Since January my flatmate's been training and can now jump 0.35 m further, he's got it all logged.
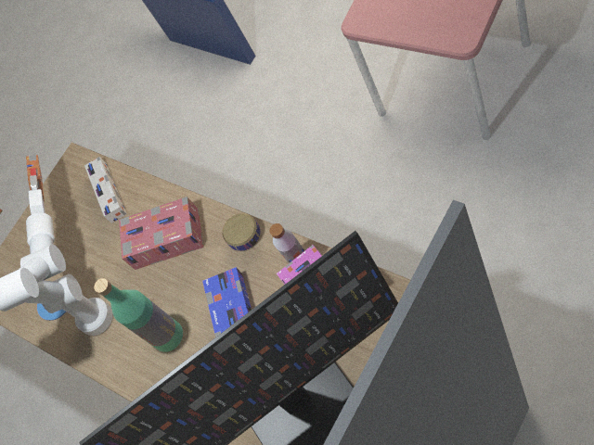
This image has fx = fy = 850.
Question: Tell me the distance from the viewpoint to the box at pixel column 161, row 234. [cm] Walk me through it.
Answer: Real size ≈ 19.2 cm
Edge pixels: (121, 246), (198, 220)
Apparent size = √((198 - 121)² + (246 - 220)²) = 81 px
Depth = focal length × real size / apparent size = 850 × 19.2 / 81 = 201.5 cm
